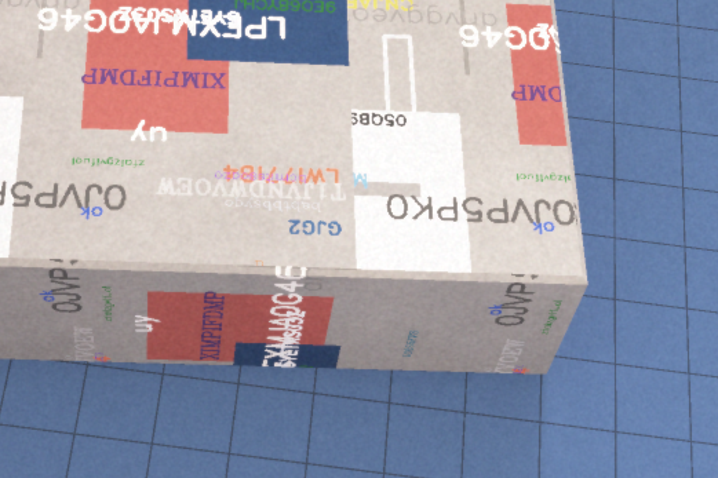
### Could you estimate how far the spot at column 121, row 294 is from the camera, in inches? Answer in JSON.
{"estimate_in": 8.4}

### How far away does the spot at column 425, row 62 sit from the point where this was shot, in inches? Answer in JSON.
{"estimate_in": 9}

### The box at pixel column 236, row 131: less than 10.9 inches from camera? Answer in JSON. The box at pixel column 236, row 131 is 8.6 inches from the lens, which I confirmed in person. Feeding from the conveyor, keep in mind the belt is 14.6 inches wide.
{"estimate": true}

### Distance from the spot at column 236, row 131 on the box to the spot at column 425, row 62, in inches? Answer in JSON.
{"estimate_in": 1.1}

